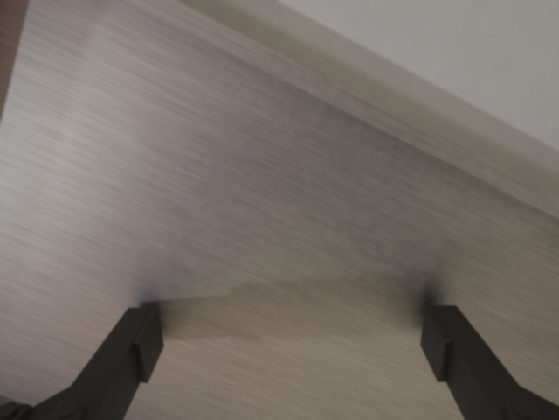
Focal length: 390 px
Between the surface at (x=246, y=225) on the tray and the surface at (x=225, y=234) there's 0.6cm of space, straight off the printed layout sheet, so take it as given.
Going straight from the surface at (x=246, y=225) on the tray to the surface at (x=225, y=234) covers 0.6cm.
